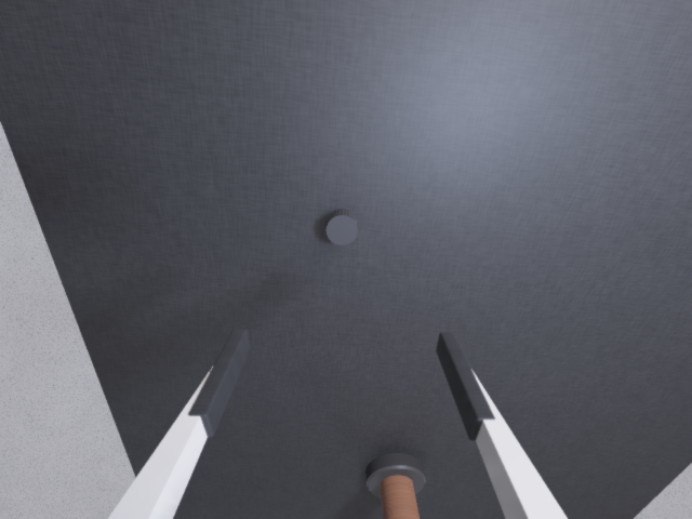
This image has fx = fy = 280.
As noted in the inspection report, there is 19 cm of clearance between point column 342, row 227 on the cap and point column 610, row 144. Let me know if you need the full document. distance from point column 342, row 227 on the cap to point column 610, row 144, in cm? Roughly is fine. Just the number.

19

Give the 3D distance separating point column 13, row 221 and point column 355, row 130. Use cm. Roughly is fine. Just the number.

126

